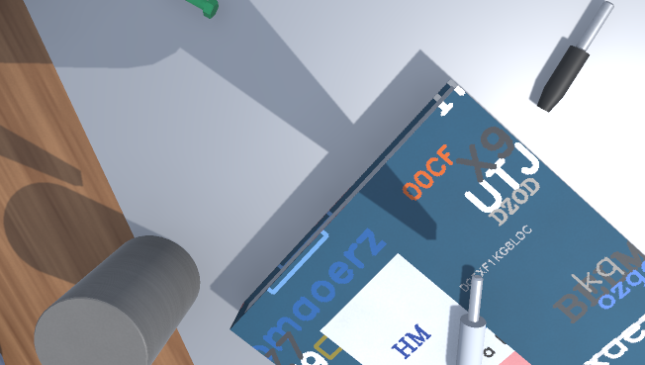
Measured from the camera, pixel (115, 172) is 8.5 inches away.
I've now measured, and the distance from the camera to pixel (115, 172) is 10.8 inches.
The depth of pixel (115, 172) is 10.8 inches.
